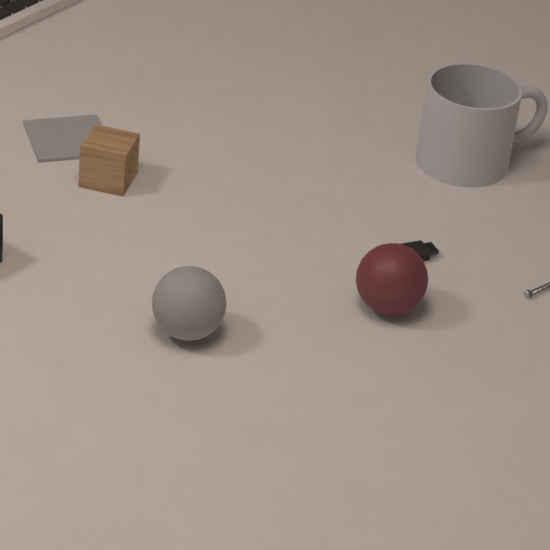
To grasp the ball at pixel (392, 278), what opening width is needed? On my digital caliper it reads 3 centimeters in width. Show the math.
Real size ~ 3.0 cm (given)
No estimate is needed, so the answer is 3.0 cm.
